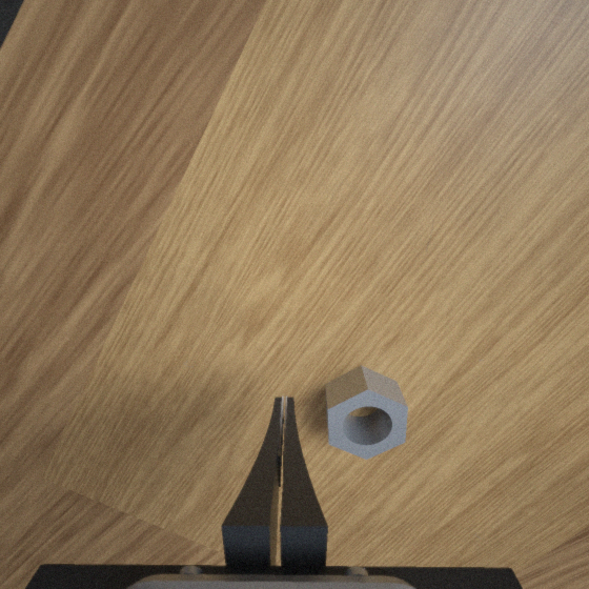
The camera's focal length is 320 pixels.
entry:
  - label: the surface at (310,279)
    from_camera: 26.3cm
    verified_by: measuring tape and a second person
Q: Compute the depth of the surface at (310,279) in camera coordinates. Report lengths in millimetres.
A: 263 millimetres
